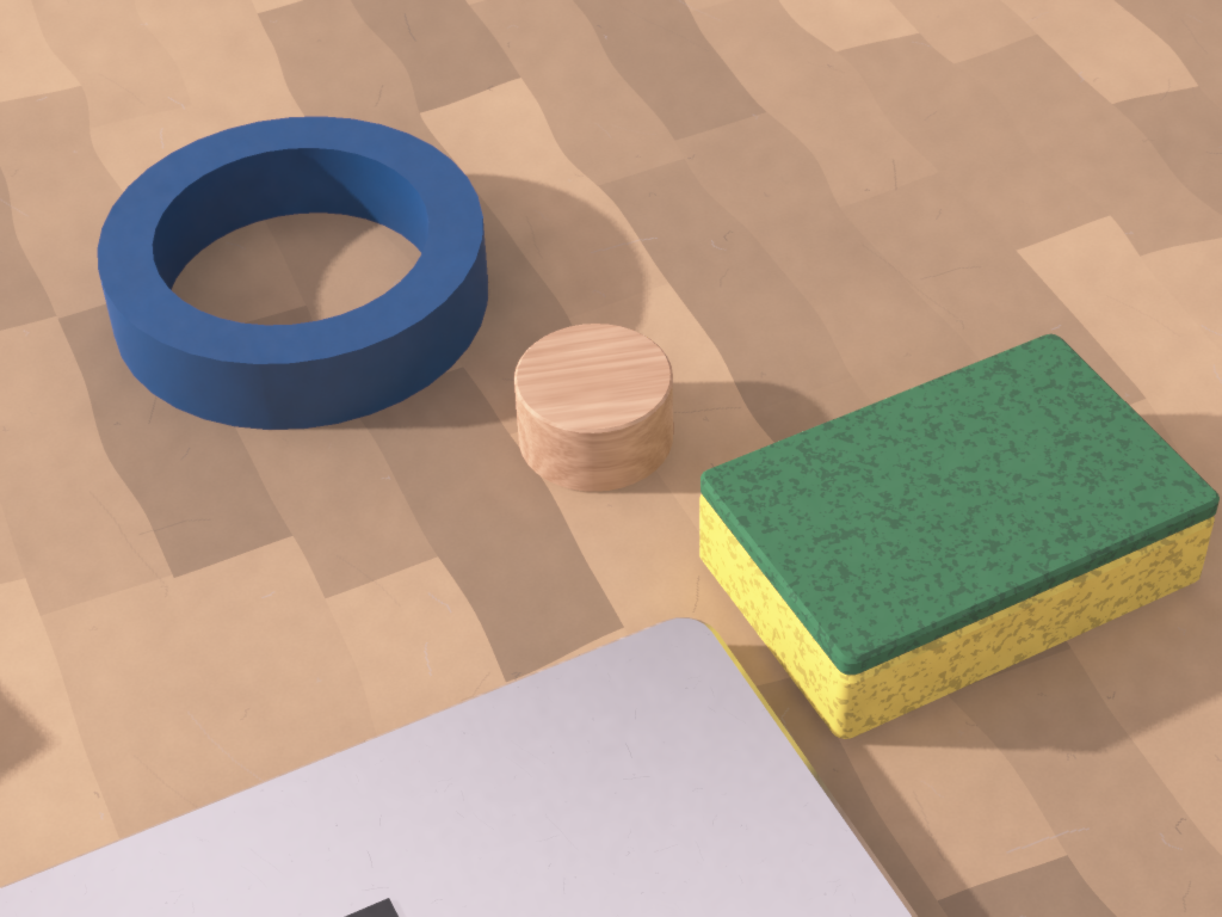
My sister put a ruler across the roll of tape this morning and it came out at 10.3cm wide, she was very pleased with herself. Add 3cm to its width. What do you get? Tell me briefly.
It works out to 13.3cm.
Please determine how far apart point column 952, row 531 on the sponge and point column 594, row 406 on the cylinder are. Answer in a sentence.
Point column 952, row 531 on the sponge and point column 594, row 406 on the cylinder are 10cm apart.
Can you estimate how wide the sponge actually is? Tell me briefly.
The sponge measures 7.4cm across.
